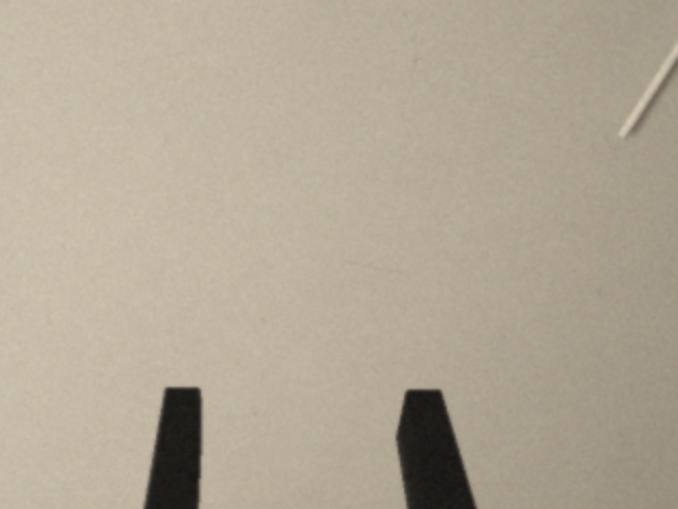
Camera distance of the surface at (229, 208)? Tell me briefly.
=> Depth: 14.1 inches.
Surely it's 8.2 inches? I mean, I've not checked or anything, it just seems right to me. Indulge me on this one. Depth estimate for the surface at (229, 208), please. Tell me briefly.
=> It's about 14.1 inches away.
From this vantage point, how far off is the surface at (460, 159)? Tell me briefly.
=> Depth: 13.7 inches.
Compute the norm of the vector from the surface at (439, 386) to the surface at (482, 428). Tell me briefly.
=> Looks like 1.5 inches.
